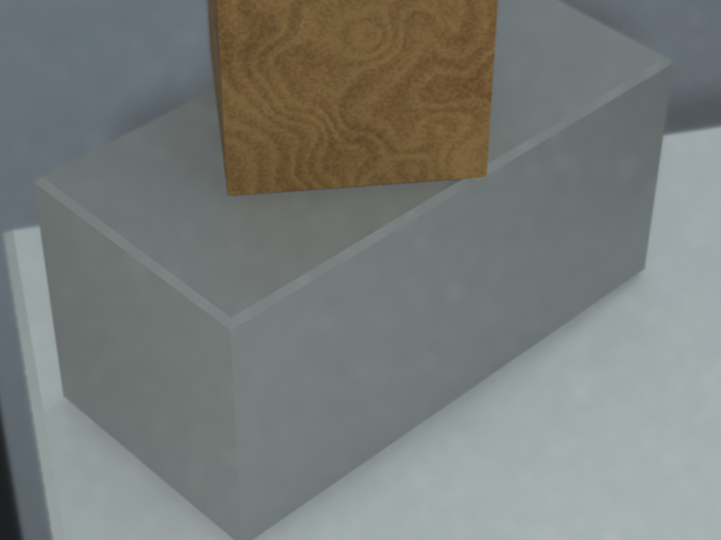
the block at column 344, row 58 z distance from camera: 28.3 cm
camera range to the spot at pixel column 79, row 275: 30.6 cm
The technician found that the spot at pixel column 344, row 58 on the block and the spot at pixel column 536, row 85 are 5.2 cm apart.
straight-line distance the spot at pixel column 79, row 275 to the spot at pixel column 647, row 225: 11.3 cm
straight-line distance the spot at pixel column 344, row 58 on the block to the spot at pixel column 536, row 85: 5.2 cm
